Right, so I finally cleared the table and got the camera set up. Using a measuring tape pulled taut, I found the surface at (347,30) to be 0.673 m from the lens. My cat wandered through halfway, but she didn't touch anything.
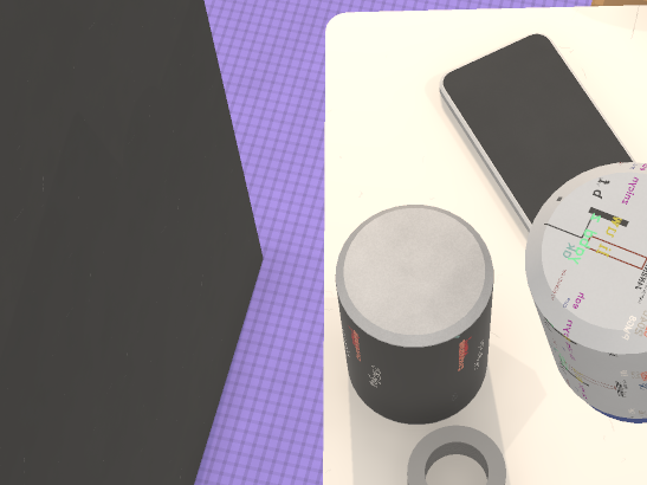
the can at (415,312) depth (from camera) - 0.52 m
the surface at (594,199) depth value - 0.359 m
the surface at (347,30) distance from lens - 0.673 m
